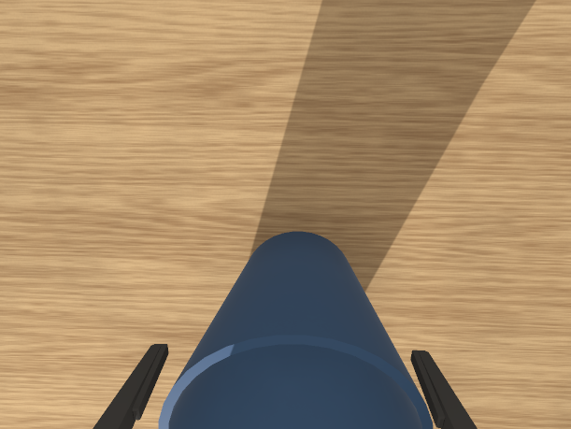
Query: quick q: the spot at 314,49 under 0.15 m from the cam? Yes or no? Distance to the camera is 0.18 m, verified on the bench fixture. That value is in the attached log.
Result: no
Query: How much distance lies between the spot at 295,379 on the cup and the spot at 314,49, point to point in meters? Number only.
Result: 0.16
